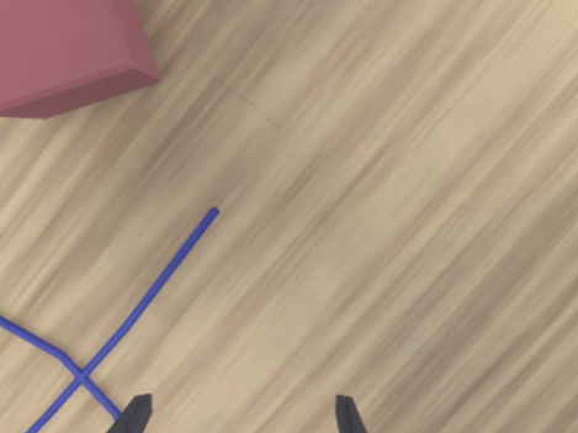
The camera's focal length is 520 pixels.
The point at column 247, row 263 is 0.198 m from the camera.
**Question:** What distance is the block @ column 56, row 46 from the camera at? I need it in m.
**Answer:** 0.141 m.

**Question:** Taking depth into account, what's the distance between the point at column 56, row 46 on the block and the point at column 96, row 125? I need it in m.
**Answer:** 0.049 m.

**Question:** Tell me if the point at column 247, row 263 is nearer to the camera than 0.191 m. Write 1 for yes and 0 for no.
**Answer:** 0

